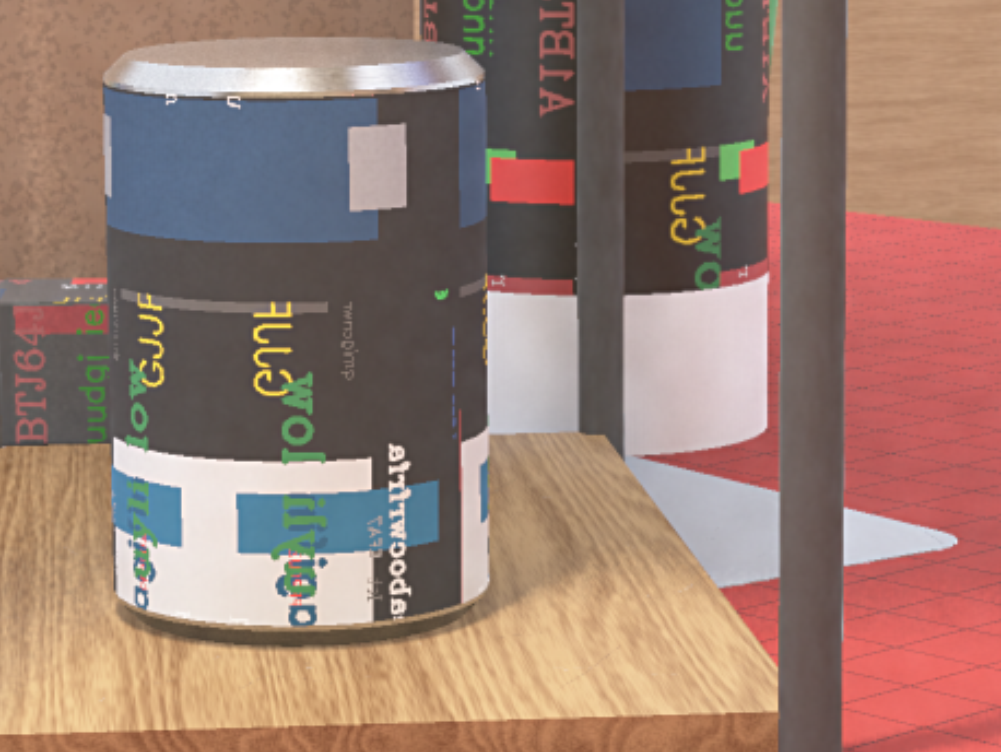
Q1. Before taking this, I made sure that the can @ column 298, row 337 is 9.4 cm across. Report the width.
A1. 9.4 cm

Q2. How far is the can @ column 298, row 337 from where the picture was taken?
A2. approximately 97.1 cm

